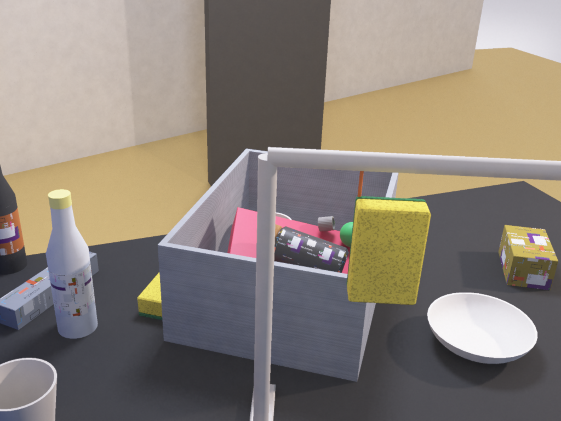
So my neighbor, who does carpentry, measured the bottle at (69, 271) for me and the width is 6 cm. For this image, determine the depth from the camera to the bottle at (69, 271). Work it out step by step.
True span ≈ 6.0 cm (as stated)
Opposite edges: (48, 266), (89, 261)
Span in the image = √((89 - 48)² + (266 - 261)²) = 41 px
Focal length ≈ 620 px
Distance = focal length · true span / span in the image = 620 · 6.0 / 41 = 90.7 cm
